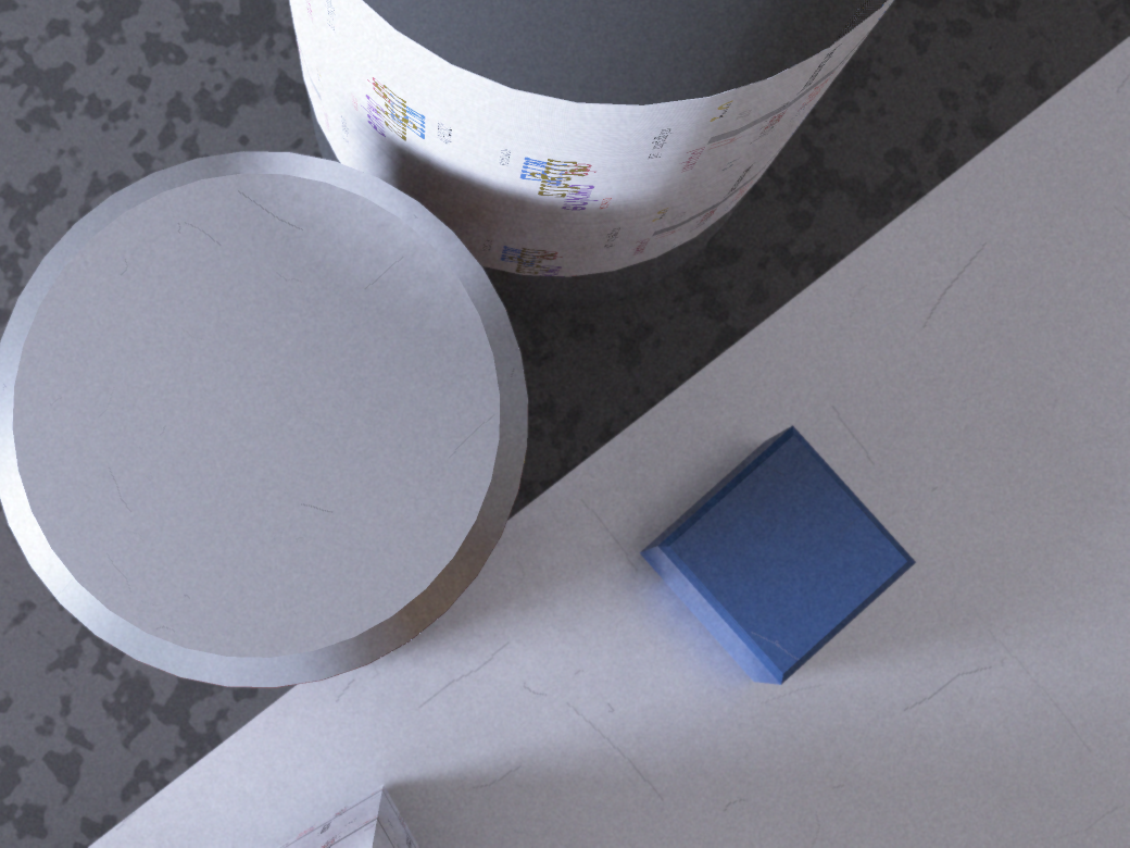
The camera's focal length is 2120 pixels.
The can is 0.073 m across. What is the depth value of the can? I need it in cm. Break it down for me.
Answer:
True span = 7.3 cm (as stated)
Endpoints: (3, 504), (512, 334)
Span in pixels = sqrt((512 - 3)^2 + (504 - 334)^2) = 537 px
Distance from the camera = focal length * true span / span in pixels = 2120 * 7.3 / 537 = 28.8 cm
